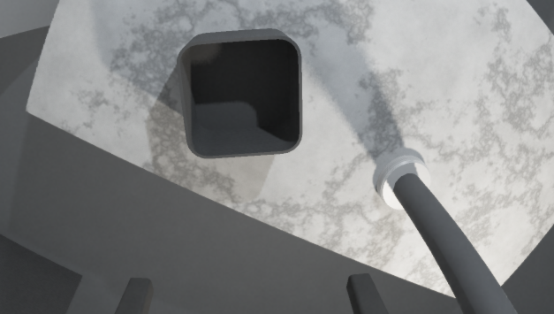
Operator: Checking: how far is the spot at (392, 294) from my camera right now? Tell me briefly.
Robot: 1758 mm or so.
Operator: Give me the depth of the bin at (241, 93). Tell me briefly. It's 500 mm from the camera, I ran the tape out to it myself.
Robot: The camera is 500 mm from the bin at (241, 93).
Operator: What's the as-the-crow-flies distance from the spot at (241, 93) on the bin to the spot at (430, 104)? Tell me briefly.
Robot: Straight line: 301 mm.
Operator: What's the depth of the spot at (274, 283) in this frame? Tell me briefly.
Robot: 1732 mm from the camera.
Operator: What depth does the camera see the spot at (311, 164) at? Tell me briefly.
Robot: The depth is 565 mm.
